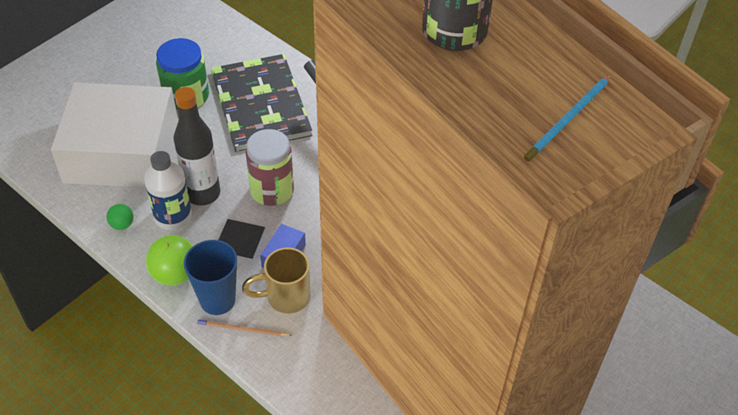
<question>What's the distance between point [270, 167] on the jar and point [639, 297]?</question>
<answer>about 24.3 inches</answer>
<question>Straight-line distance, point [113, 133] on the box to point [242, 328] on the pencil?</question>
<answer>about 15.9 inches</answer>
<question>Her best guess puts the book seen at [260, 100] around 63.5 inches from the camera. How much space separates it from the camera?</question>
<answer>about 68.8 inches</answer>
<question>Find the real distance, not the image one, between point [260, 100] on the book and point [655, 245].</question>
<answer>about 33.6 inches</answer>
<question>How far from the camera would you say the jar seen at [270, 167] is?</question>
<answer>about 60.5 inches</answer>
